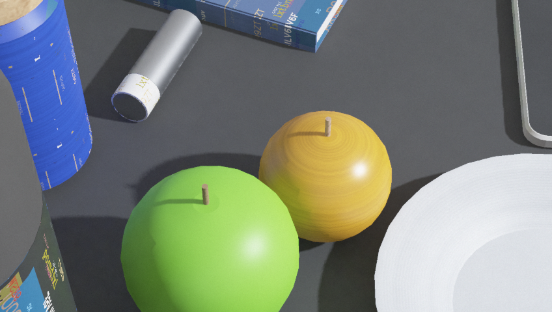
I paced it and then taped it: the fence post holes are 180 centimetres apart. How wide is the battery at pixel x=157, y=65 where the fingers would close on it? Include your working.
Depth: about 50.7 cm
Opposite edges: (141, 54), (174, 76)
Size in pixels = sqrt((174 - 141)^2 + (76 - 54)^2) = 40 px
Focal length: about 960 px
Real size = depth * size in pixels / focal length = 50.7 * 40 / 960 = 2.1 cm
